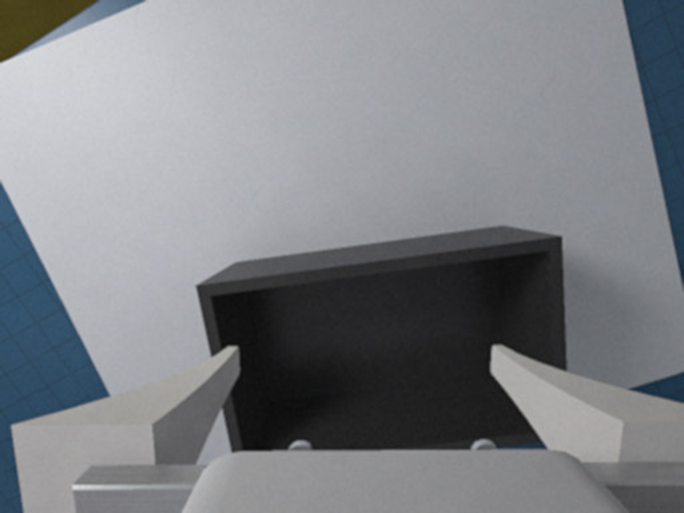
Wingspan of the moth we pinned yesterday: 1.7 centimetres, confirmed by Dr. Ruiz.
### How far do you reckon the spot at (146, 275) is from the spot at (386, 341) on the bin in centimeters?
approx. 18.6 centimetres

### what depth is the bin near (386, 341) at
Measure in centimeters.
approx. 26.4 centimetres

